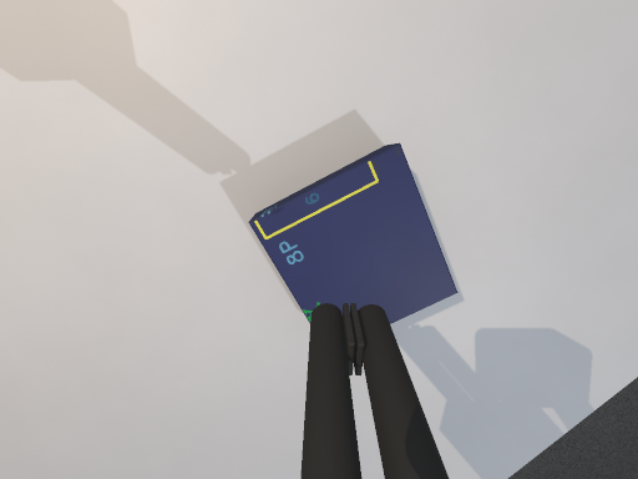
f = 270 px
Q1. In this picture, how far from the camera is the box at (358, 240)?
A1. 0.125 m

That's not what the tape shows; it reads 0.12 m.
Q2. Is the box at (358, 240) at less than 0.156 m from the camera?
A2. yes

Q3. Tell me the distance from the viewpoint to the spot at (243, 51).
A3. 0.116 m

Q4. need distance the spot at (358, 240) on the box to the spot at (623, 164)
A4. 0.148 m

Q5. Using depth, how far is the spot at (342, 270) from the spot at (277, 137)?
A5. 0.069 m

